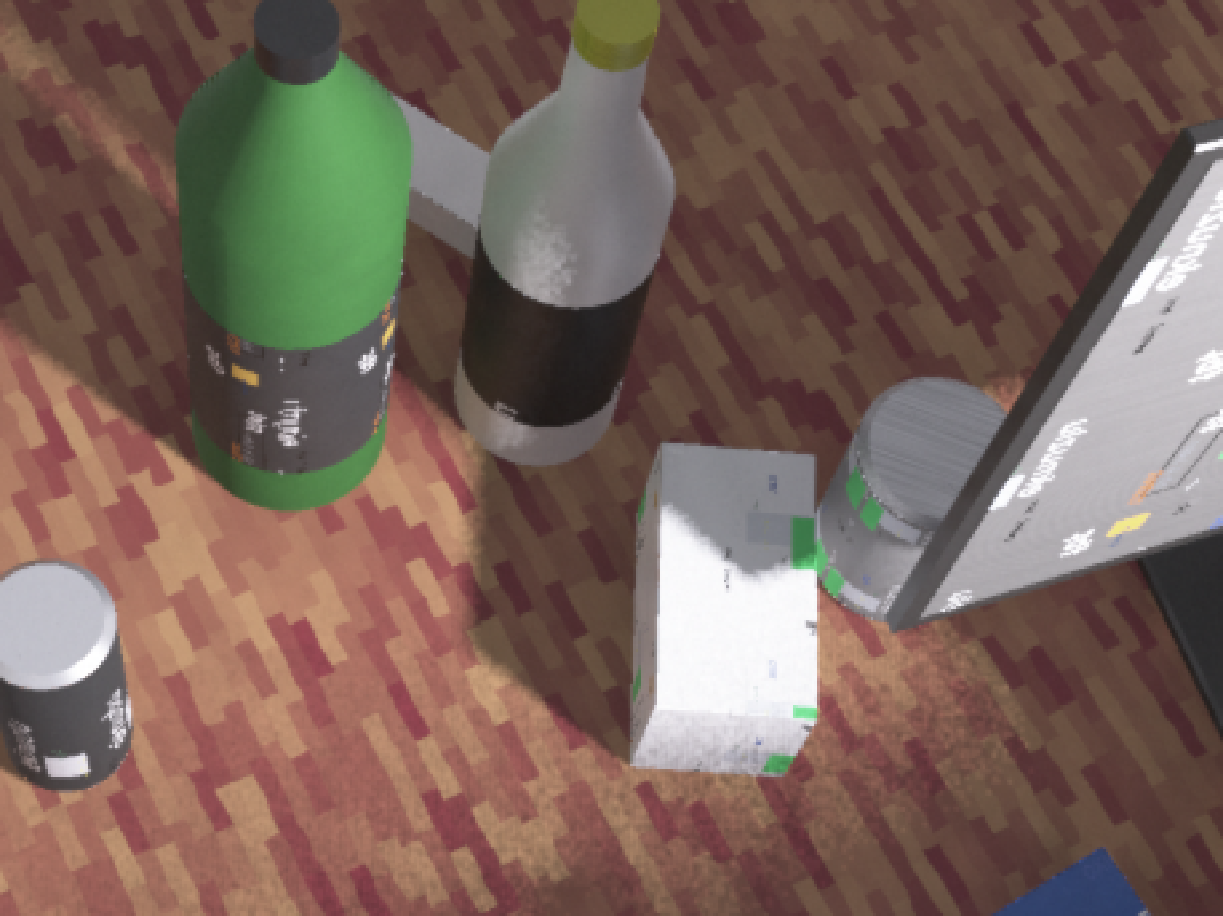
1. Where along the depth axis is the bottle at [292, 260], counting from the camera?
around 88.5 centimetres
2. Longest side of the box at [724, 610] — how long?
around 13.9 centimetres
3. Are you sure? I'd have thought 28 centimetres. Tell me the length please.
around 13.9 centimetres
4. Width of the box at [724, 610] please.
around 7.9 centimetres
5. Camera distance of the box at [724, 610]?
around 100.9 centimetres
